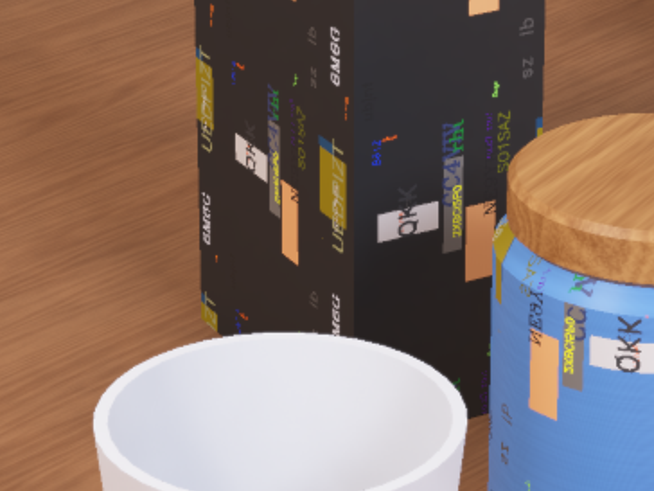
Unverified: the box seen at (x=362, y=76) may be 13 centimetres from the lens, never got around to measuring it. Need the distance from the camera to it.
86.5 centimetres, roughly.

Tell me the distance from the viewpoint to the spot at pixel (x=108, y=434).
That's 68.5 centimetres.

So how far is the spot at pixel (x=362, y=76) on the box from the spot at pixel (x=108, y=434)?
About 20.6 centimetres.

